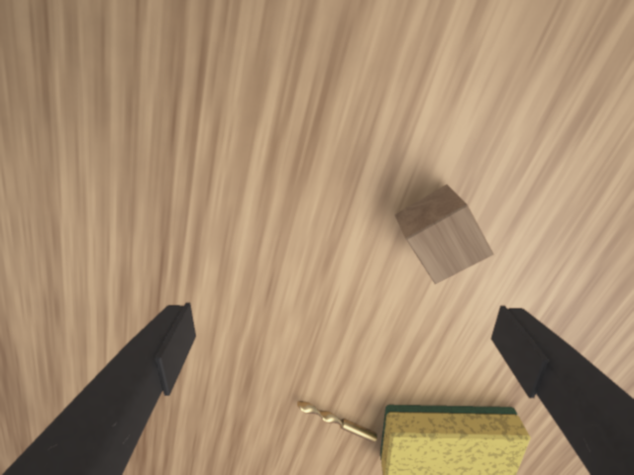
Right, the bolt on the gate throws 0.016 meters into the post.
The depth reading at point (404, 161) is 0.19 meters.
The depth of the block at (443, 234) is 0.17 meters.
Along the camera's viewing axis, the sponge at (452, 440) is 0.25 meters out.
